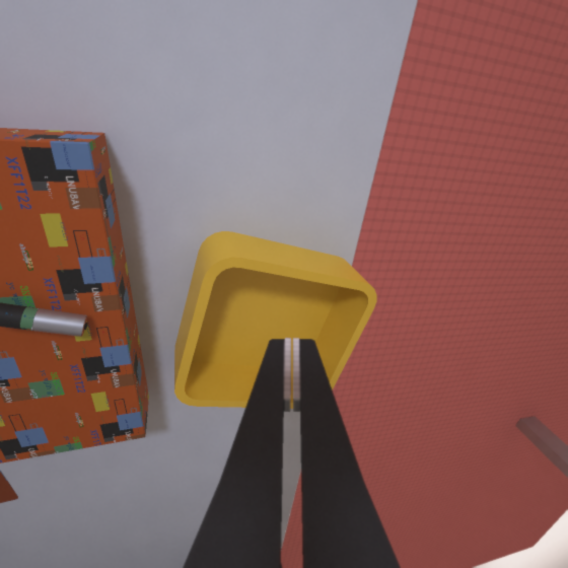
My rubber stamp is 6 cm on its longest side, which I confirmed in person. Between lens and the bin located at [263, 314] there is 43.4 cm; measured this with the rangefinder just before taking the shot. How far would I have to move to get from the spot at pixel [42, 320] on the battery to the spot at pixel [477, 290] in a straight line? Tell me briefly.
247.9 cm
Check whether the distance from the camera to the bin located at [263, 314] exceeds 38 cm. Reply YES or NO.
YES.
